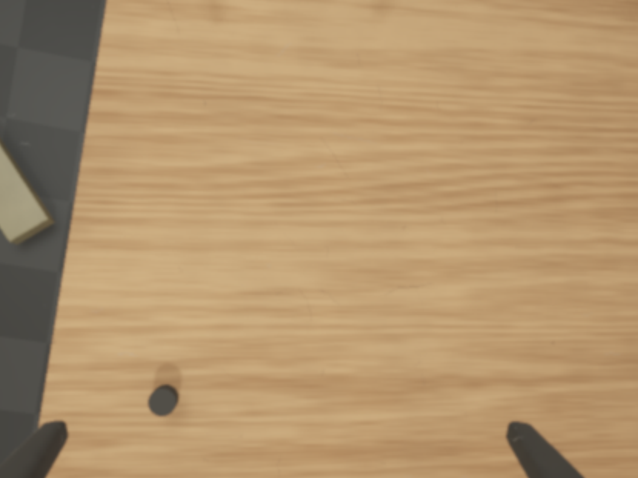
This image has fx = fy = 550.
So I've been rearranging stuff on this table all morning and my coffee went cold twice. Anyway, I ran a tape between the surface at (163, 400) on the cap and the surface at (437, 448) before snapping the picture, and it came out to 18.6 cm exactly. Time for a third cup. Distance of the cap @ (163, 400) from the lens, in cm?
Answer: 32.3
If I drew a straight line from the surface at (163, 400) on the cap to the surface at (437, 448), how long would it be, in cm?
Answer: 18.6
